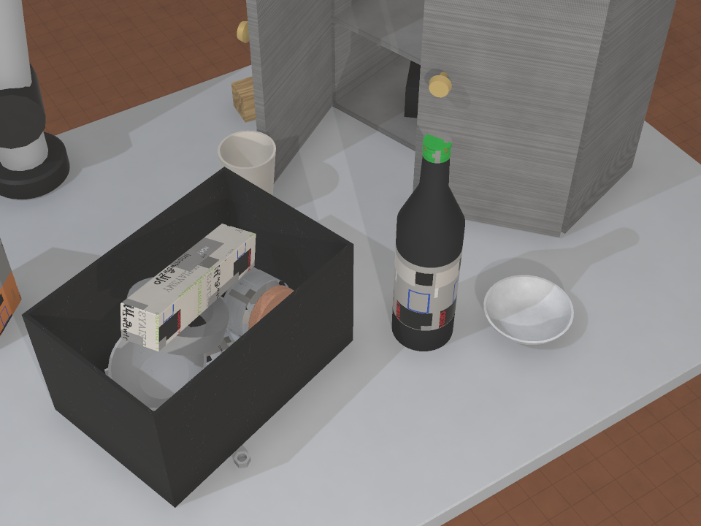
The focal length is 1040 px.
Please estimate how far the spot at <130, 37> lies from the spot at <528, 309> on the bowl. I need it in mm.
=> About 2161 mm.
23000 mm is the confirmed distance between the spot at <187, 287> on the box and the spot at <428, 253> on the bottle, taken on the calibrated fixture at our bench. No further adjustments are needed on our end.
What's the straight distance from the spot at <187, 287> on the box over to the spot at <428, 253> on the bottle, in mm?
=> It looks closer to 265 mm, so I'd double-check that 23000 mm.
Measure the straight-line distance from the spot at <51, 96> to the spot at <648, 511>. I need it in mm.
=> About 1936 mm.
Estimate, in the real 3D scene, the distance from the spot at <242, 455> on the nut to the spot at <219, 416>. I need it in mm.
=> About 82 mm.
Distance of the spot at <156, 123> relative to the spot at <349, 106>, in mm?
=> About 290 mm.
